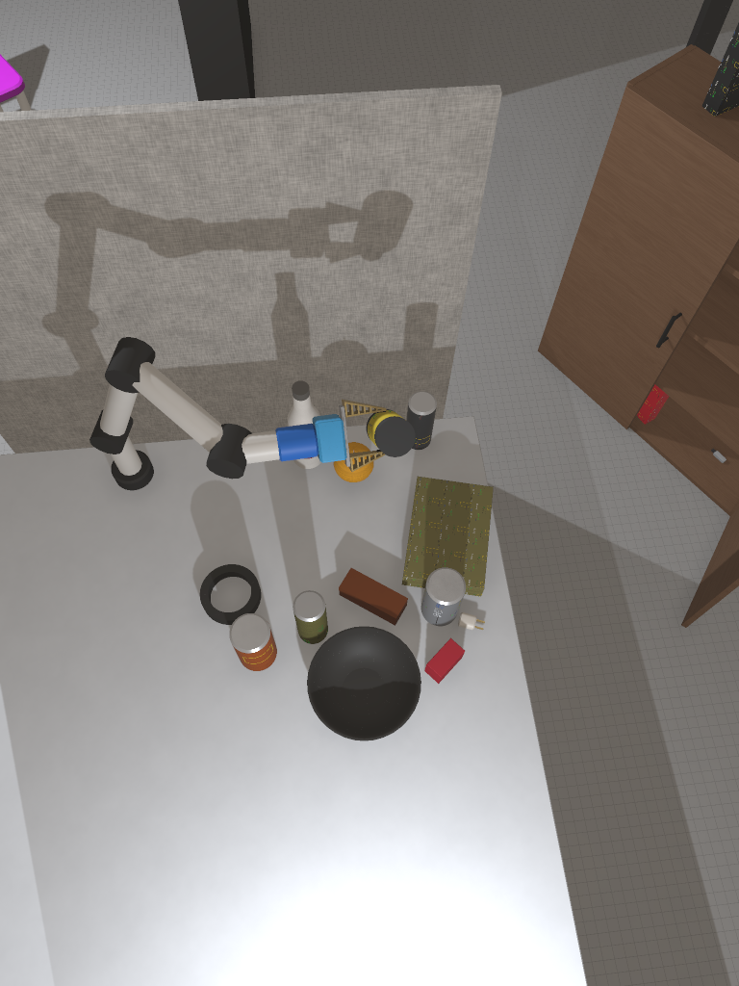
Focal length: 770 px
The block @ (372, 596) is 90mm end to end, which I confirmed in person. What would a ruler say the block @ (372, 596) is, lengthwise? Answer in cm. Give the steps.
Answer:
True size = 9.0 cm (from the question)
There's nothing to calculate: the length is 9.0 cm.
